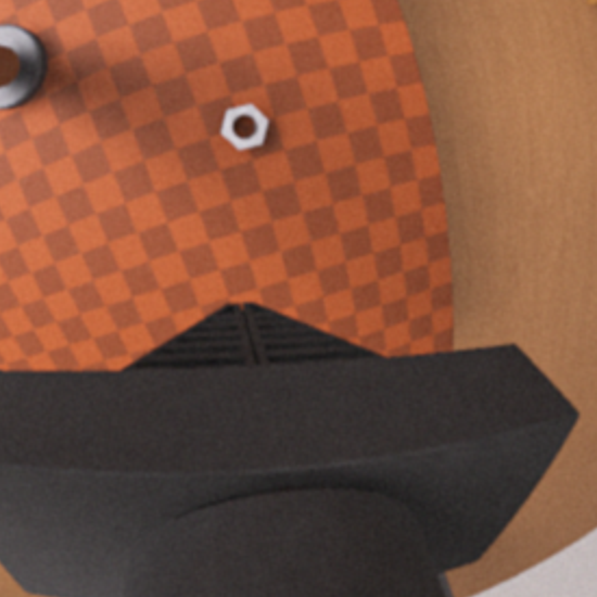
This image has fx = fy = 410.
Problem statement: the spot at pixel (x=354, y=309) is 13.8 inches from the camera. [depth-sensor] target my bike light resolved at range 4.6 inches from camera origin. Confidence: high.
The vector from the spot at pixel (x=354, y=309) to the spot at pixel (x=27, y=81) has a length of 12.2 inches.
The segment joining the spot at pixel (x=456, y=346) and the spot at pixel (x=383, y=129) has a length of 38.3 inches.
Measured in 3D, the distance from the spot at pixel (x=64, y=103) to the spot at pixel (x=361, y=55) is 8.5 inches.
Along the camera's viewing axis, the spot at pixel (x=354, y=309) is 13.8 inches out.
